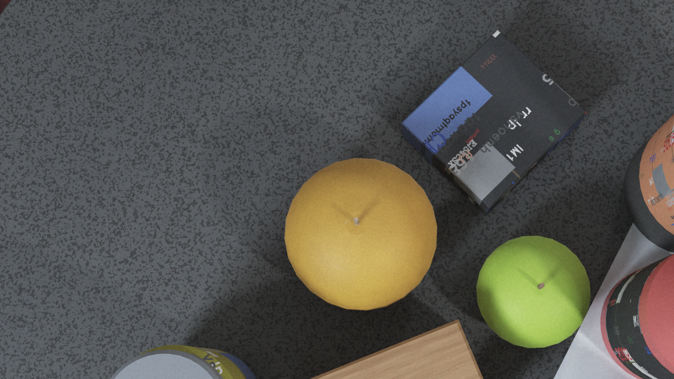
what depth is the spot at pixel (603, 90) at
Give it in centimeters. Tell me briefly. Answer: Looks like 57.2 cm.
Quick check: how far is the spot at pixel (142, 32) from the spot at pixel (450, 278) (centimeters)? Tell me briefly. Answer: approx 24.7 cm
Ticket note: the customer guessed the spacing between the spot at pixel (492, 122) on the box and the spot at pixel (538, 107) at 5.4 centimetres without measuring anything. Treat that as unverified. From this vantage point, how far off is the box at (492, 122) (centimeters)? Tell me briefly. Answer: Approximately 54.3 cm.
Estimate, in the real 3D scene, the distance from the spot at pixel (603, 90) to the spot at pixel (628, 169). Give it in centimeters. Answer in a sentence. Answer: I get 5.2 cm.
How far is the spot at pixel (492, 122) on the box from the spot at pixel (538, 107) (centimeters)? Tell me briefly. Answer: Around 2.8 cm.
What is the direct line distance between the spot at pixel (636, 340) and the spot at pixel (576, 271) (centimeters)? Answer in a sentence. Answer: I'd say 5.3 cm.
